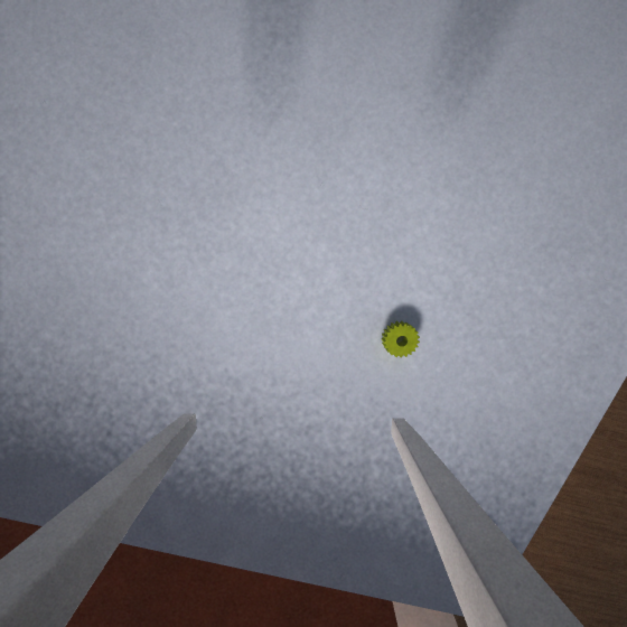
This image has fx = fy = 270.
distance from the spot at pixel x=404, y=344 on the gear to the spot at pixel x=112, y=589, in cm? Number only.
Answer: 57.4
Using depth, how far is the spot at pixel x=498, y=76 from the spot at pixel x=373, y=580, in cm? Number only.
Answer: 46.4
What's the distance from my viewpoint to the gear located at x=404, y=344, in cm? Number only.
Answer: 21.8
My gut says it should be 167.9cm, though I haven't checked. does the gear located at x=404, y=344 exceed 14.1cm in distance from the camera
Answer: yes
